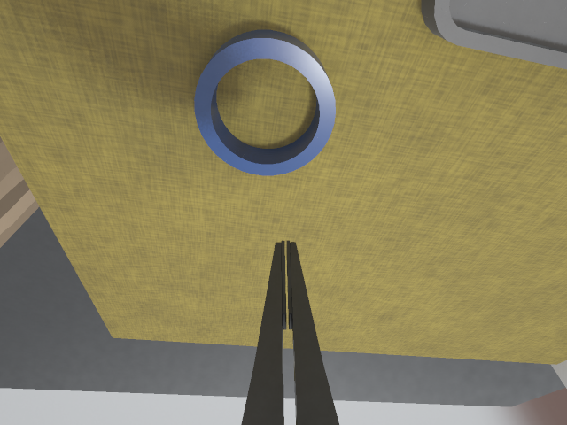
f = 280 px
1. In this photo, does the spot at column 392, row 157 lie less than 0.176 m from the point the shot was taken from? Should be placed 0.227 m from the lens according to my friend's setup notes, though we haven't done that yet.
no
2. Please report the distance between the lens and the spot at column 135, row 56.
0.19 m
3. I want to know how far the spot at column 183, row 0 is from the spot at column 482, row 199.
0.306 m
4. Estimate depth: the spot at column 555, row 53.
0.173 m
